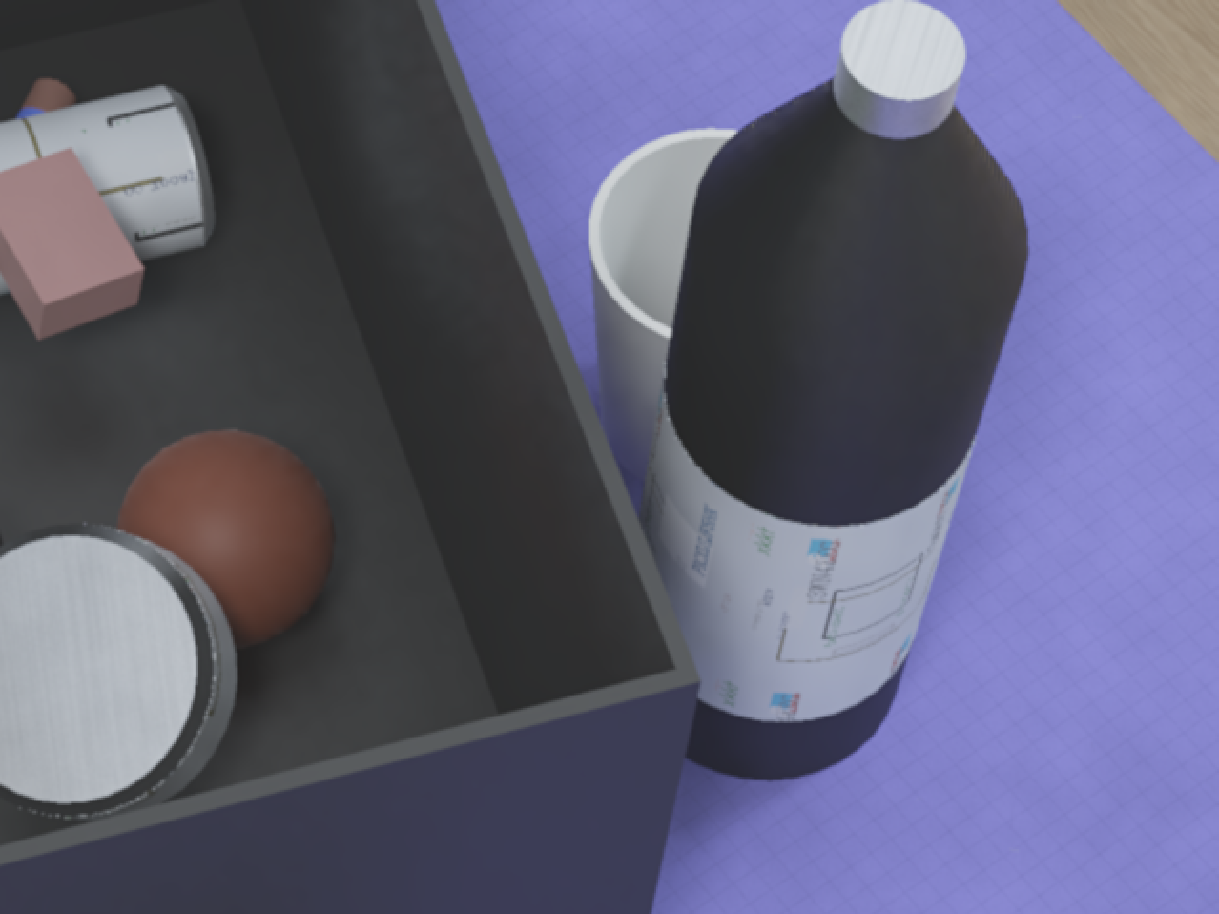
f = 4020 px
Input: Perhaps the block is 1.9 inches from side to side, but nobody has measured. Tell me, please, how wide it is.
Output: approx. 1.5 inches
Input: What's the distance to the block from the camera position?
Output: approx. 48.5 inches
